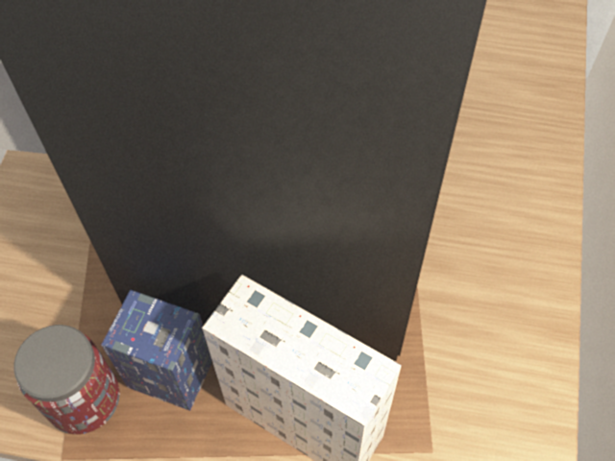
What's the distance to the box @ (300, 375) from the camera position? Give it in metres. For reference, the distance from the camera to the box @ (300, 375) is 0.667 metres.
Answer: Depth: 0.667 metres.
